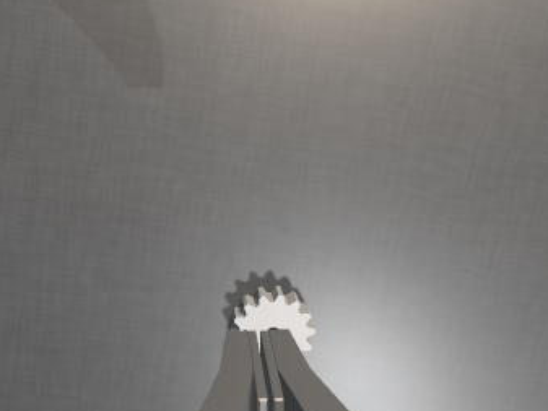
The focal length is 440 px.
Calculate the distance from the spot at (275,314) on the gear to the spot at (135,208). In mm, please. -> About 94 mm.
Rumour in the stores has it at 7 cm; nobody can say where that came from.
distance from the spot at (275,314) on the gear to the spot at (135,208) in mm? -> Roughly 94 mm in a straight line.
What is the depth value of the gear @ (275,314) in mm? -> It's roughly 241 mm from the lens.
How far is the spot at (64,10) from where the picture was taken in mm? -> Its depth is about 207 mm.
